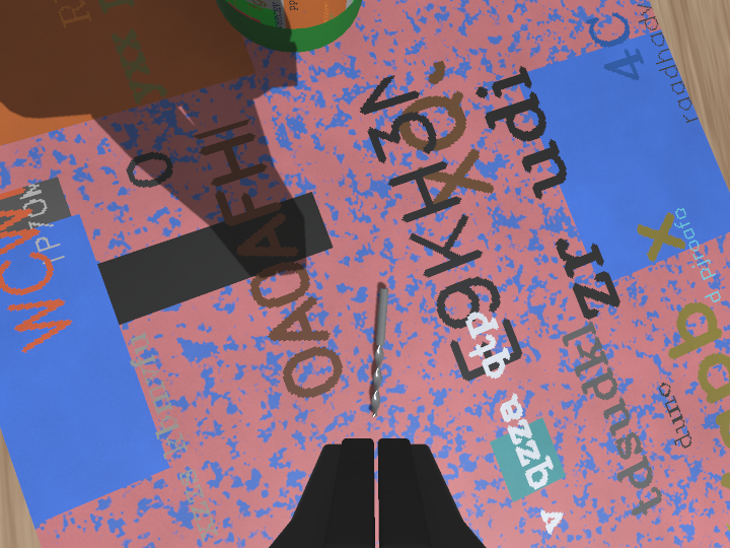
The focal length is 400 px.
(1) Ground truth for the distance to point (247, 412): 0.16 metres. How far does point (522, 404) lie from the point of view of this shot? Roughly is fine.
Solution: approximately 0.17 metres
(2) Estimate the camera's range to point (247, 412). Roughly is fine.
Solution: 0.16 metres
